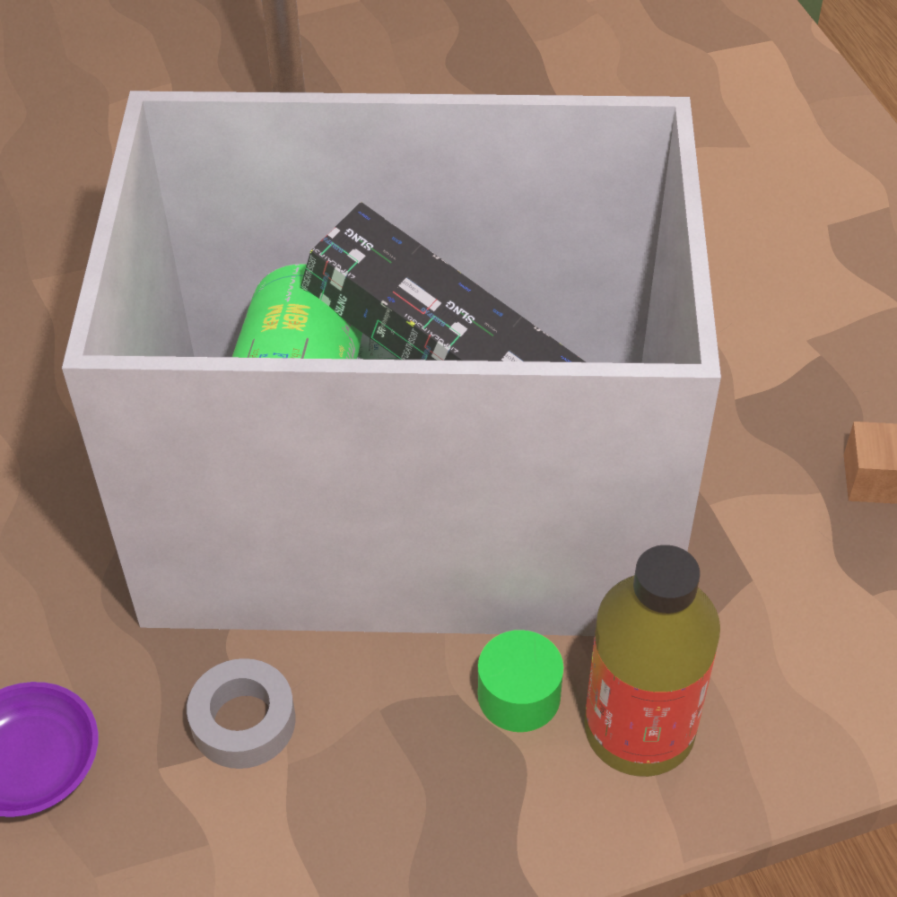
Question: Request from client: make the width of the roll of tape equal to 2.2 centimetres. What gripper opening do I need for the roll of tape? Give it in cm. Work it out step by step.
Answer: Depth ≈ 82.5 cm
Edges: (190, 726), (292, 700)
Apparent size = √((292 − 190)² + (726 − 700)²) = 105 px
Focal length ≈ 1550 px
Physical size = depth × apparent size / focal length = 82.5 × 105 / 1550 = 5.6 cm
